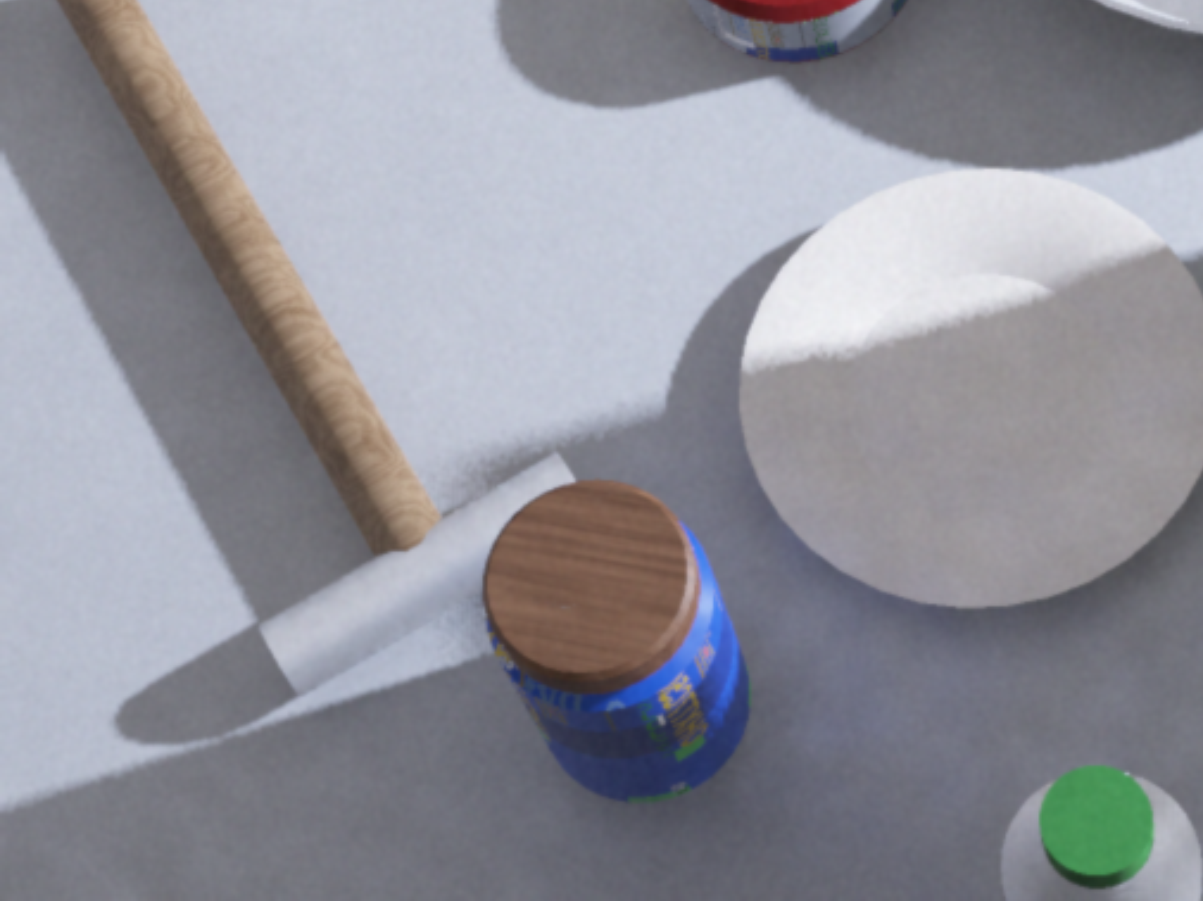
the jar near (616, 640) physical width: 6.5 centimetres
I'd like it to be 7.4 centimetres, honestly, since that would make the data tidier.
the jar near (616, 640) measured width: 6.5 centimetres
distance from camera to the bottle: 85 centimetres
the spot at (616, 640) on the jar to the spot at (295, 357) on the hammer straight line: 20.5 centimetres
